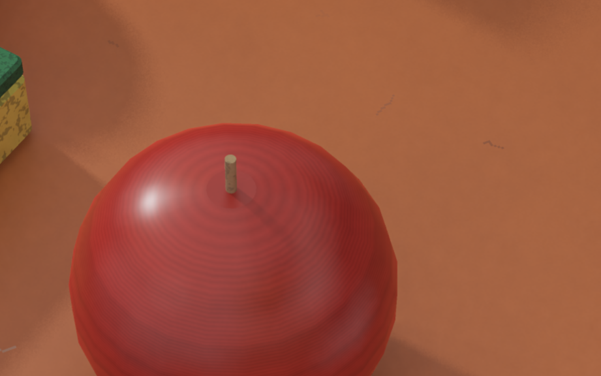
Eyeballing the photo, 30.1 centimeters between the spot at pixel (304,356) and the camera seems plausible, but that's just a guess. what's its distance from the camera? Approximately 41.7 centimeters.
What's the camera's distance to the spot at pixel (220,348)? Somewhere near 41.2 centimeters.
